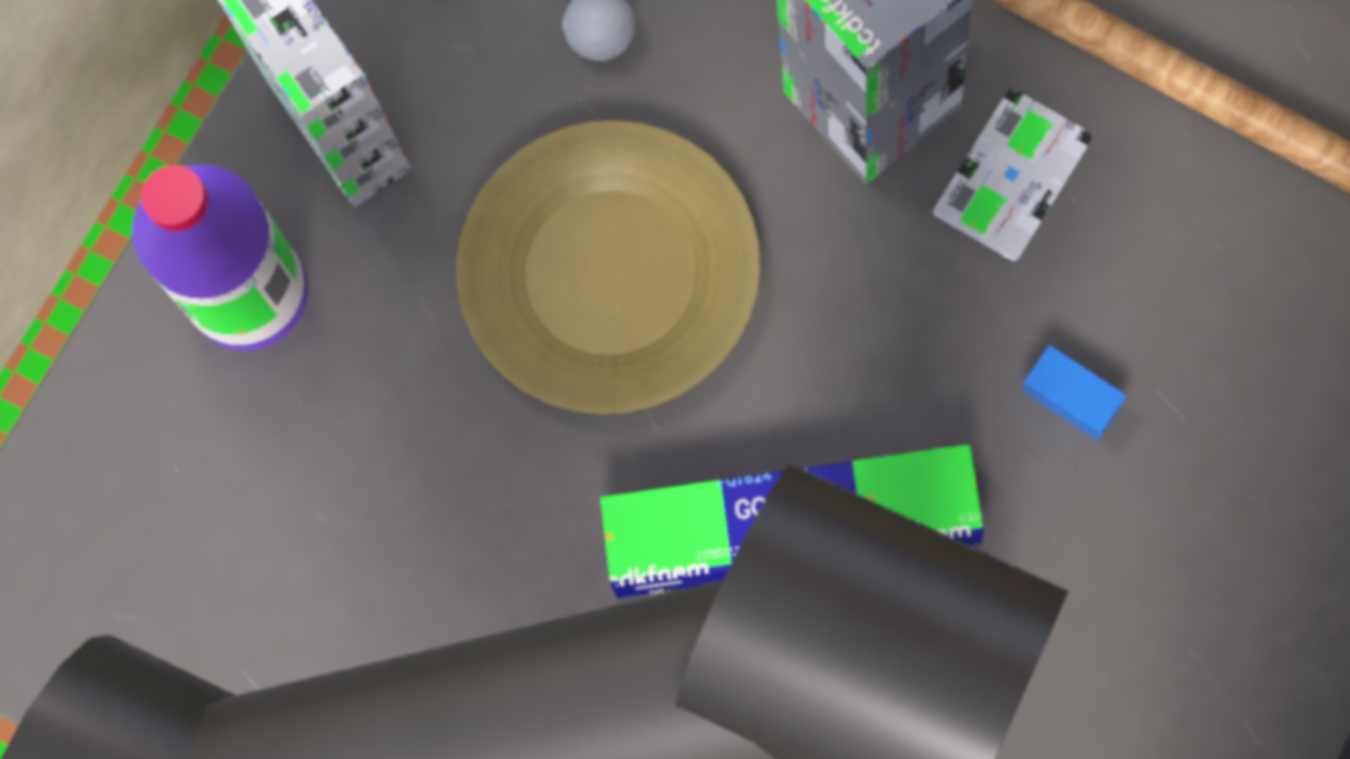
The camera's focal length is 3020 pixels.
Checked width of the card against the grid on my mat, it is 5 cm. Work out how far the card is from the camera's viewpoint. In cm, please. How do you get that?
Physical span = 5.0 cm, as given
Endpoints: (972, 149), (1053, 199)
Span in pixels = √((1053 − 972)² + (199 − 149)²) = 95 px
Distance = focal length × physical span ÷ span in pixels = 3020 × 5.0 ÷ 95 = 158.9 cm
